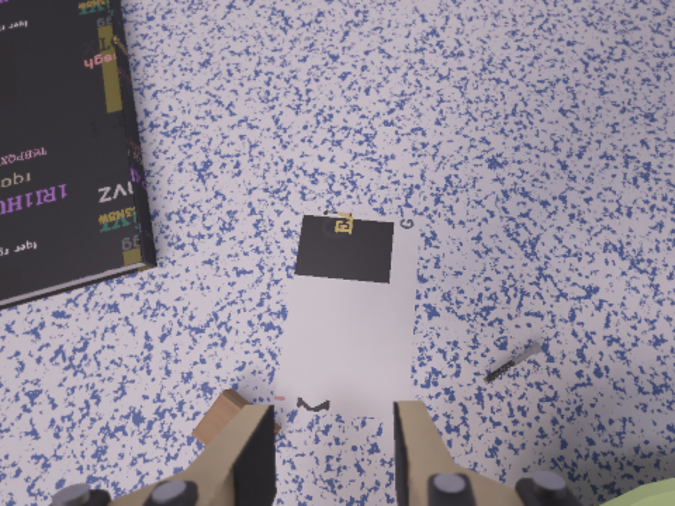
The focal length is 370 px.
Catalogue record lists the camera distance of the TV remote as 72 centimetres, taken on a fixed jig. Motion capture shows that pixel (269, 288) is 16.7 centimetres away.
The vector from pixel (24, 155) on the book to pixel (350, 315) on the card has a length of 16.7 centimetres.
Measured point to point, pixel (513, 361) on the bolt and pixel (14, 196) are 22.7 centimetres apart.
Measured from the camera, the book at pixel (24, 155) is 18.5 centimetres away.
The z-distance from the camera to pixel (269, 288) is 16.7 centimetres.
